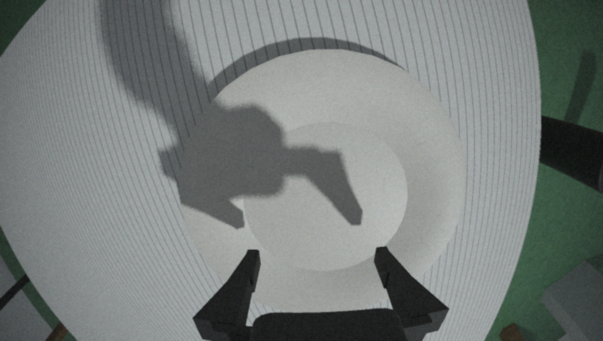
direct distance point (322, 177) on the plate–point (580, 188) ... 91.4 in
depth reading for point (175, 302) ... 9.6 in
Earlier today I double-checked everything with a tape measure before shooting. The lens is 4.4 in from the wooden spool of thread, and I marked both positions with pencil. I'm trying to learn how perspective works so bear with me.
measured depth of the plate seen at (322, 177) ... 7.3 in
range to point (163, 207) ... 8 in
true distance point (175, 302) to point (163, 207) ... 5.3 in
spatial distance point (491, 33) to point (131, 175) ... 13.5 in
